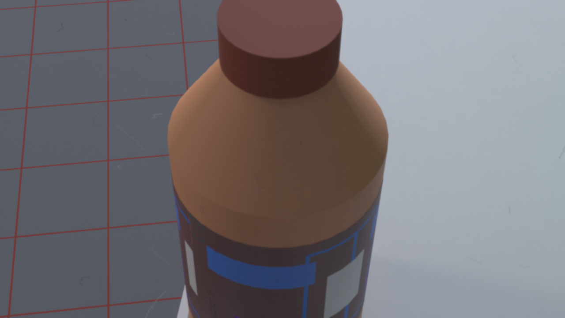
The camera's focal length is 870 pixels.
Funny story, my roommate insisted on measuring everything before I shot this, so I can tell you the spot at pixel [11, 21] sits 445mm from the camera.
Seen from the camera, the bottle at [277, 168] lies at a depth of 233mm.
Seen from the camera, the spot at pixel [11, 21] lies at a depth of 445mm.
